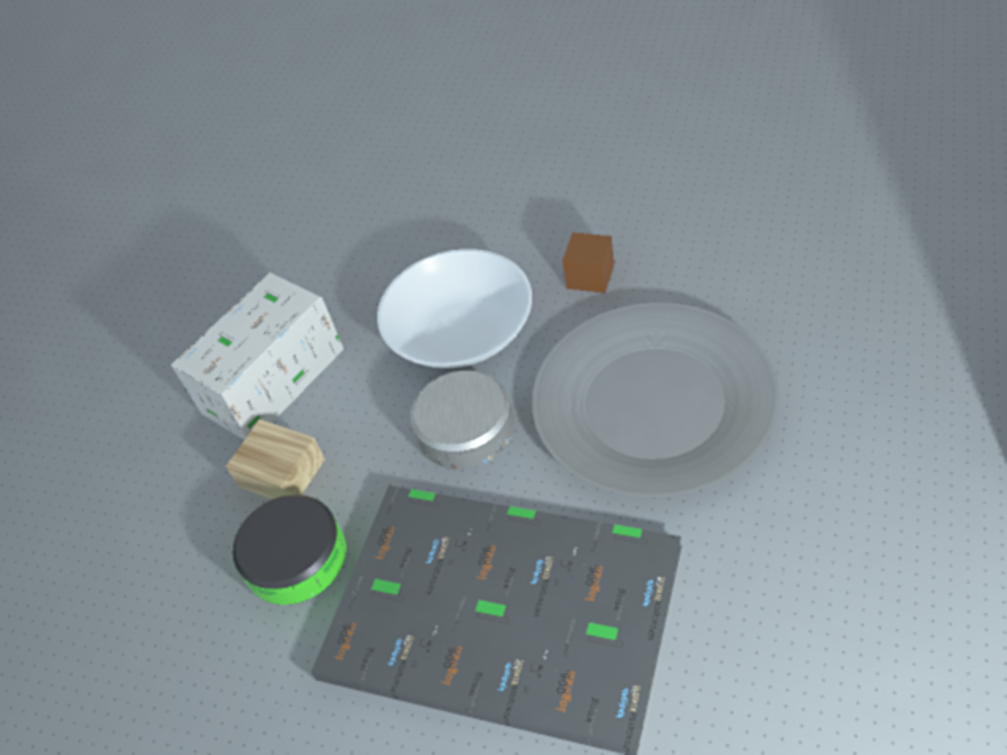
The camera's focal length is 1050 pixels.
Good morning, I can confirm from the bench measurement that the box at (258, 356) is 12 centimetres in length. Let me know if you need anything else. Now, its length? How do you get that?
True size = 12.0 cm (from the question)
Answer: 12.0 cm
